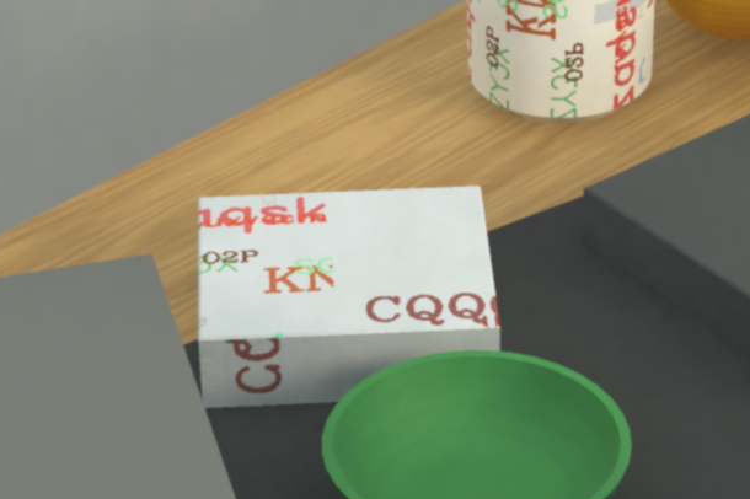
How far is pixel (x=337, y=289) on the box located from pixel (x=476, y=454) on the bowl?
approximately 7 centimetres
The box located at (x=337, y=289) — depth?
approximately 92.9 centimetres
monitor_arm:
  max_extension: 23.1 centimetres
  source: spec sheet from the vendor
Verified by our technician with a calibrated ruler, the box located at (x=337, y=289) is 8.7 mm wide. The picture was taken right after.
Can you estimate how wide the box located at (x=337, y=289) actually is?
Roughly 8.7 centimetres. The 8.7 mm figure must have the wrong number or unit.
